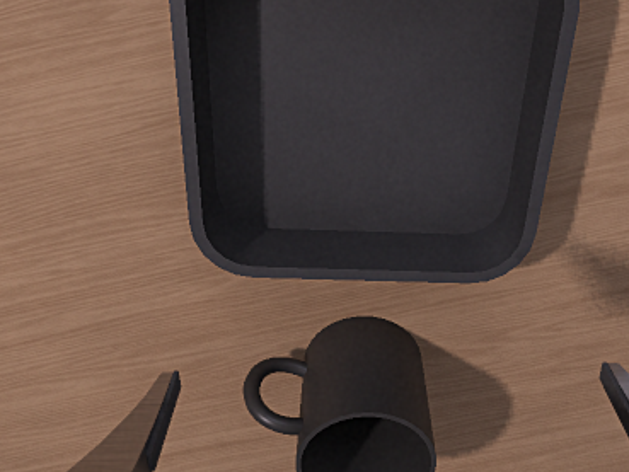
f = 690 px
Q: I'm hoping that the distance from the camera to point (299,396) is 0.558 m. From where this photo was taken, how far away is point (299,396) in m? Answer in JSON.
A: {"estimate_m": 0.485}
